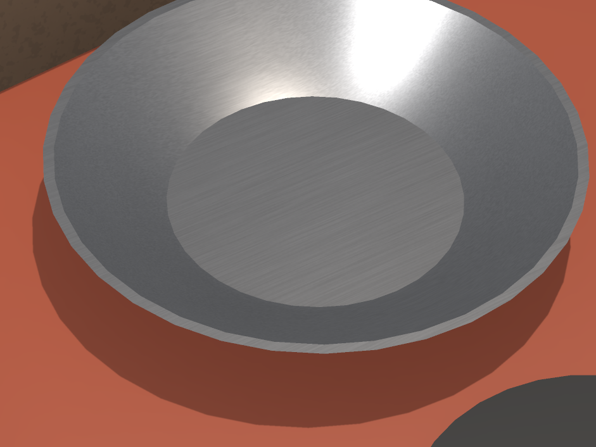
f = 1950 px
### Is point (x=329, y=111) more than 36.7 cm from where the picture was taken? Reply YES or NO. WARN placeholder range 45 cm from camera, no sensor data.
YES.

